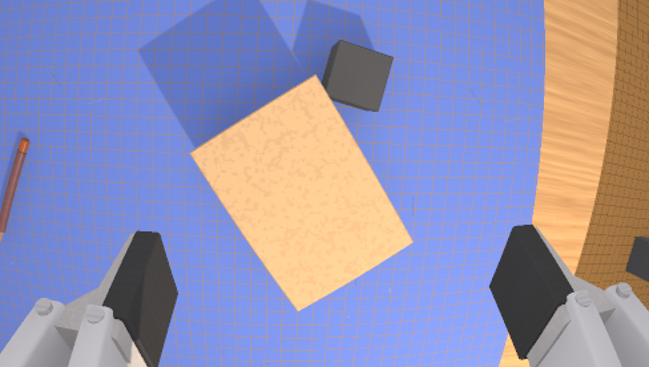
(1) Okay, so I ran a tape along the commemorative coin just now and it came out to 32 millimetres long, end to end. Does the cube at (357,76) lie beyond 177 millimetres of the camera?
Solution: yes
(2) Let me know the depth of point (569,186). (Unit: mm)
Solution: 331 millimetres
